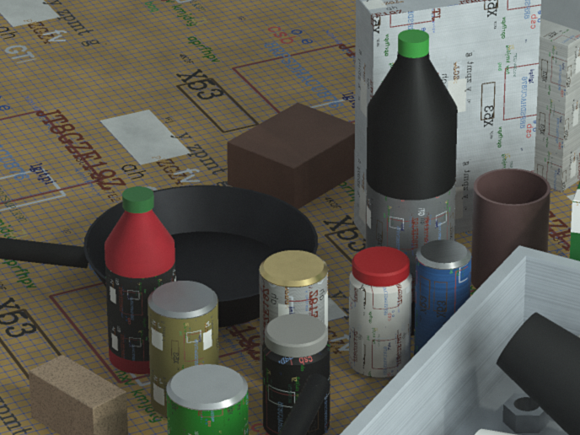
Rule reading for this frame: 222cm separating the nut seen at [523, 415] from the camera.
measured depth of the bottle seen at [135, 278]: 226cm
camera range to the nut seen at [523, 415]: 222cm
